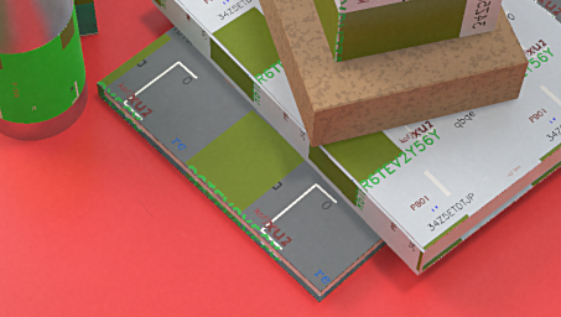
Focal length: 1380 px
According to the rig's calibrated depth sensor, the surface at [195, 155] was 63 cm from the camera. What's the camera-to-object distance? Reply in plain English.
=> The z-distance from the camera to the surface at [195, 155] is 63 cm.
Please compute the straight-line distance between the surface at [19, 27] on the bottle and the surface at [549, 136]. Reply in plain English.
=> A straight line from the surface at [19, 27] on the bottle to the surface at [549, 136] would be 23.7 cm long.
